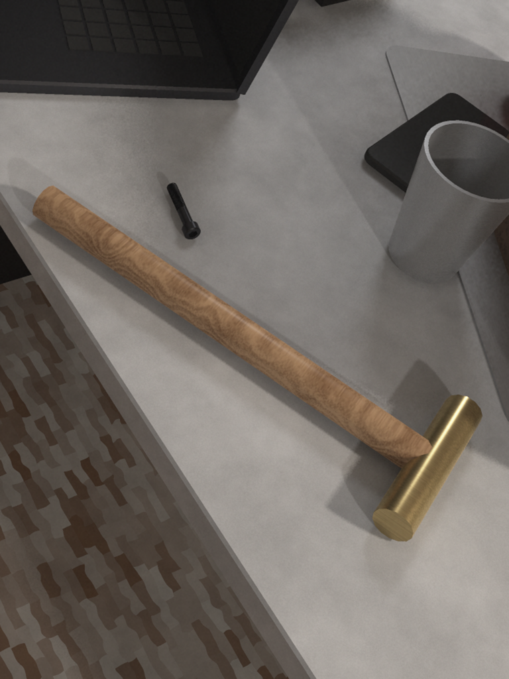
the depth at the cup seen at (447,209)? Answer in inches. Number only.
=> 26.4
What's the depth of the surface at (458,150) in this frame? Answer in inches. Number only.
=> 28.2
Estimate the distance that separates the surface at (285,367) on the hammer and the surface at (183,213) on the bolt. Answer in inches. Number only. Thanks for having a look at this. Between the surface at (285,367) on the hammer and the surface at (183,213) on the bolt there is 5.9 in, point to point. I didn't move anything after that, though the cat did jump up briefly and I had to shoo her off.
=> 5.9
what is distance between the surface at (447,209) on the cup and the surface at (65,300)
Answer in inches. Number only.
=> 10.4
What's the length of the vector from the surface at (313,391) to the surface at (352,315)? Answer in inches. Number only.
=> 3.8
